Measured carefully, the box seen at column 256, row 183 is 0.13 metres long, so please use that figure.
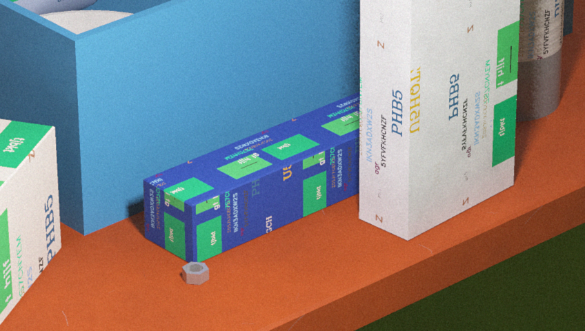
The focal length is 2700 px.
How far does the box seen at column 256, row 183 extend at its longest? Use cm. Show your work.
Physical size = 13.0 cm (from the question)
So the length is 13.0 cm.
